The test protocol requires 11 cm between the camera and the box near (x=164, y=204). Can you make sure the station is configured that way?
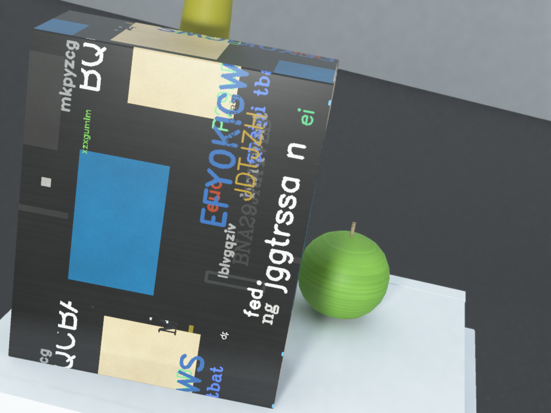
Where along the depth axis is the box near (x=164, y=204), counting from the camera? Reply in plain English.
Depth: 51.7 cm.
